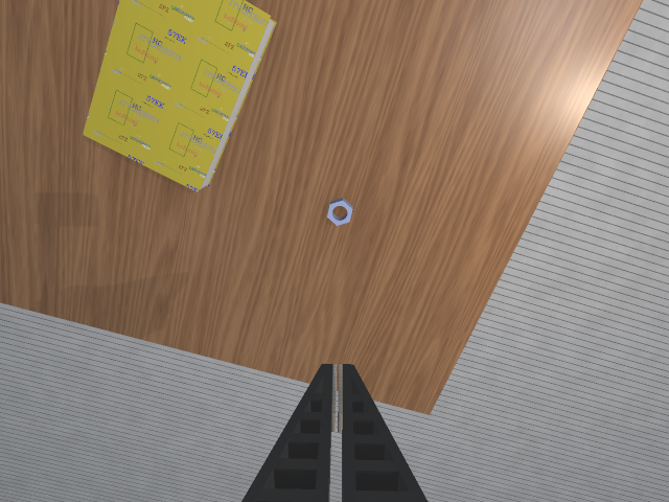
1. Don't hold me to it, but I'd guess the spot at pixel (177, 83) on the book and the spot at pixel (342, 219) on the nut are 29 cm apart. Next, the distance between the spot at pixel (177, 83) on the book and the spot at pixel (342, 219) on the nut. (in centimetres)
21
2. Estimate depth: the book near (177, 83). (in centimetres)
36.3
